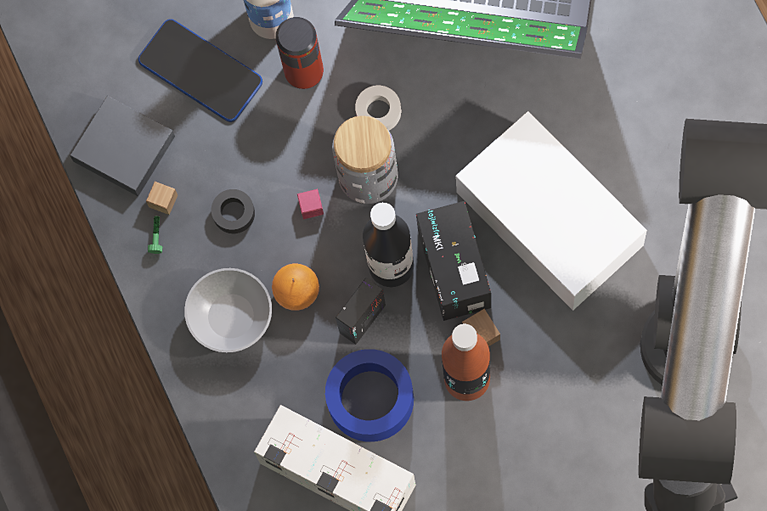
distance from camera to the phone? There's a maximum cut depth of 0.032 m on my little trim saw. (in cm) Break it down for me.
Real span ≈ 7.5 cm
Edge pixels: (185, 93), (215, 47)
Apparent span = √((215 - 185)² + (93 - 47)²) = 55 px
Focal length ≈ 2360 px
Depth = focal length · real span / apparent span = 2360 · 7.5 / 55 = 321.8 cm
